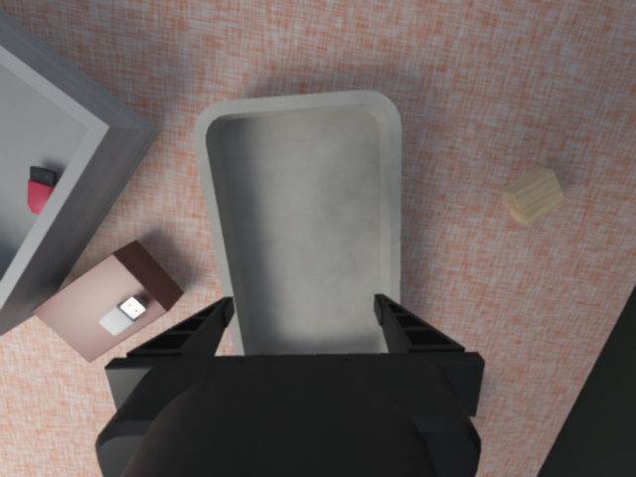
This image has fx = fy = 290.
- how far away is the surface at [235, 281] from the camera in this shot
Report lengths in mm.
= 204
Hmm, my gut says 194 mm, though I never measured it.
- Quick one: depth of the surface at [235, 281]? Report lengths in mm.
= 204
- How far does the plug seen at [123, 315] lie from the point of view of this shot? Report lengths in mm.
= 192
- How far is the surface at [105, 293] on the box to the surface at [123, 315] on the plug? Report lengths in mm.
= 20
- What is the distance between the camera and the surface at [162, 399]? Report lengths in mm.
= 81
